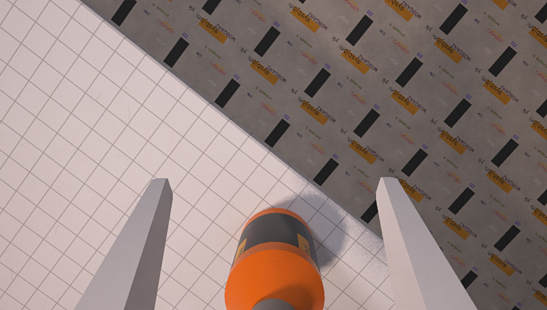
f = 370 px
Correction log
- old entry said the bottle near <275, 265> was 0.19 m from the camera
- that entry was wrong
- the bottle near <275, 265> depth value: 0.23 m
